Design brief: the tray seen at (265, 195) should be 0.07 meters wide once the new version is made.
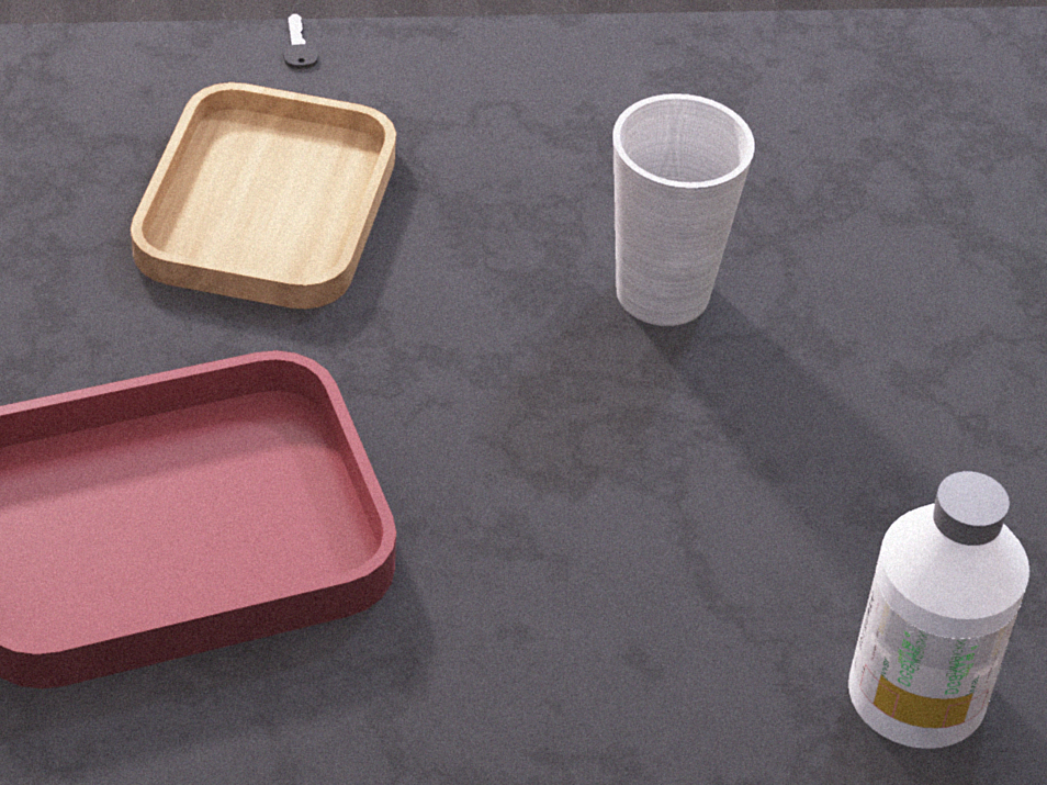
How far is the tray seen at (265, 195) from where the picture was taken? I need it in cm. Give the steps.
Actual size ≈ 11.9 cm
Edges: (154, 174), (374, 215)
Apparent size = sqrt((374 - 154)^2 + (215 - 174)^2) = 224 px
Focal length ≈ 2510 px
Distance = focal length * actual size / apparent size = 2510 * 11.9 / 224 = 133.3 cm
